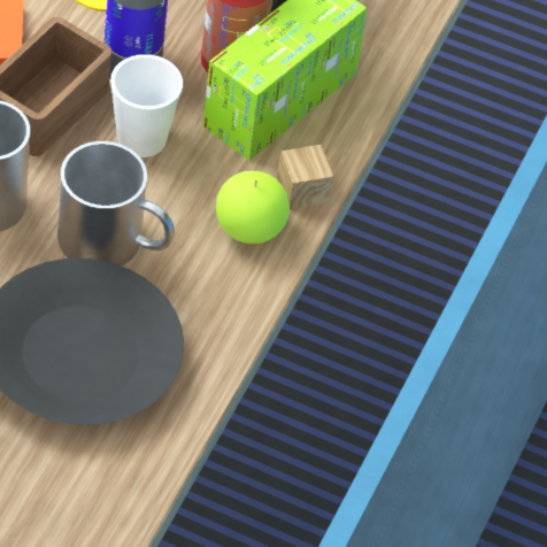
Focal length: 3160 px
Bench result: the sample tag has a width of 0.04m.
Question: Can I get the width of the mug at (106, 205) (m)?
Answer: Roughly 0.09m.

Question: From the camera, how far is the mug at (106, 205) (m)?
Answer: Roughly 3.06m.

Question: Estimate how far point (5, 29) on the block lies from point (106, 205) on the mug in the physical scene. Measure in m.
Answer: About 0.24m, straight-line.

